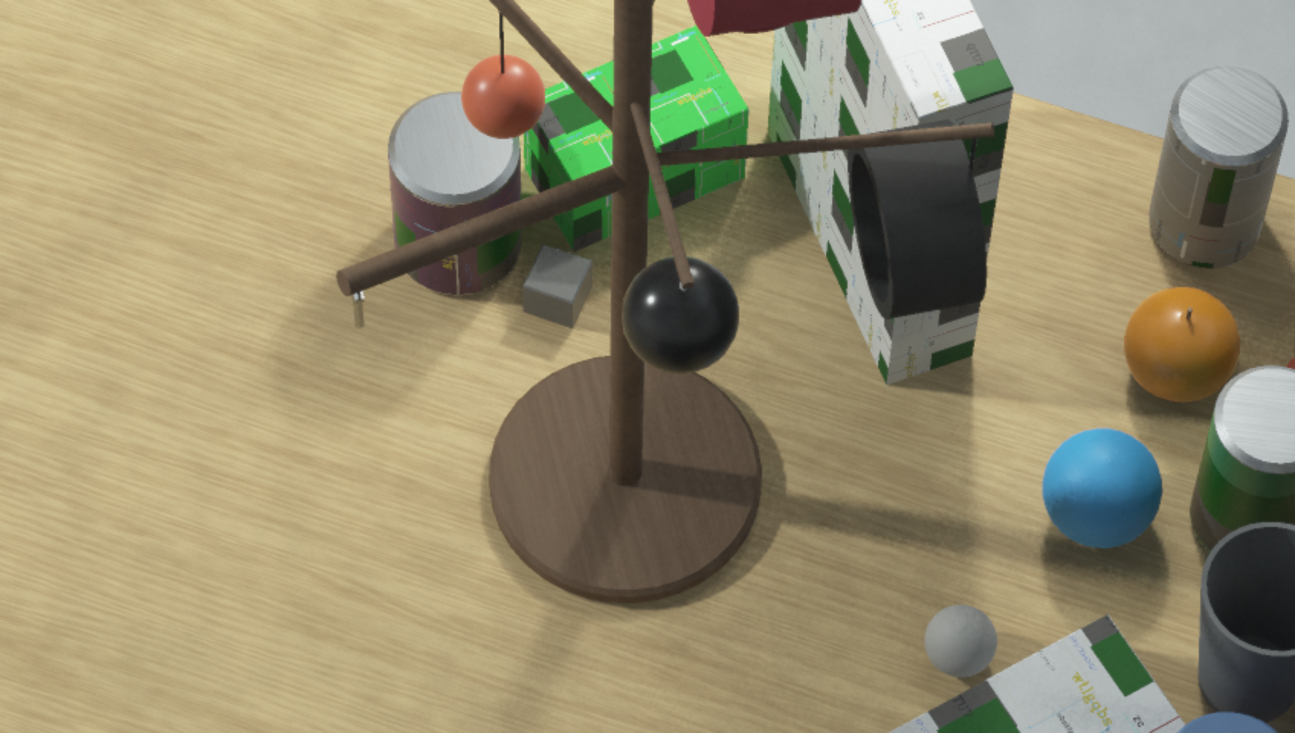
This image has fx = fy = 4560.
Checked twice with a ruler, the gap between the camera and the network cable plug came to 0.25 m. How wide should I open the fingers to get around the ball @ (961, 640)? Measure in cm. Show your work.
Distance ≈ 248.8 cm
Opposite edges: (926, 641), (996, 641)
Apparent size = 996 - 926 = 70 px
Physical size = distance · apparent size / focal length = 248.8 · 70 / 4560 = 3.8 cm
